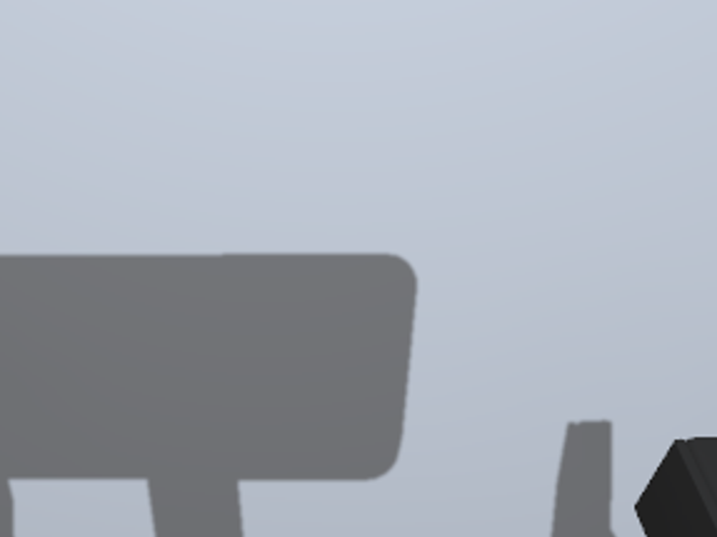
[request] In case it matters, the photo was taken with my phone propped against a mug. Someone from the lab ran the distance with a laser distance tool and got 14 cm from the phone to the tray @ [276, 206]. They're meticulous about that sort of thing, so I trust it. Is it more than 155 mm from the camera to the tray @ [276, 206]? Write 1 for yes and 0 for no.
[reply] 0
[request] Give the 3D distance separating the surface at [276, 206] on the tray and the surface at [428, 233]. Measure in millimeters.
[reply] 27
